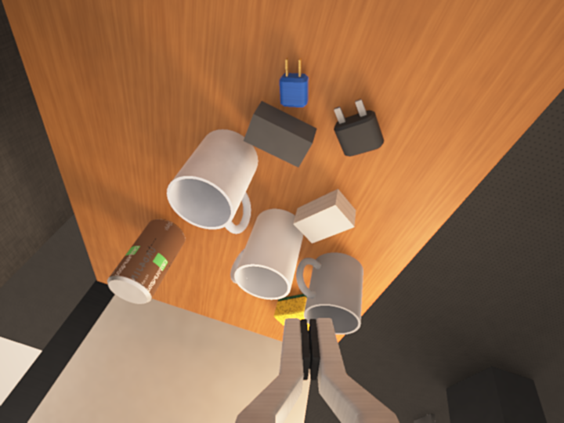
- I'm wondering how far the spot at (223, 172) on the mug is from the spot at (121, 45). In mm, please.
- About 175 mm, straight-line.
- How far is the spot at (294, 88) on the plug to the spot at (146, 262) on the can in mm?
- Approximately 322 mm.
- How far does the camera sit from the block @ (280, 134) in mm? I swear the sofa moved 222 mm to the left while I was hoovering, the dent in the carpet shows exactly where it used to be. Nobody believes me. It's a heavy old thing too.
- Roughly 340 mm from the viewpoint.
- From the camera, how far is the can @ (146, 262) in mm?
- Somewhere near 470 mm.
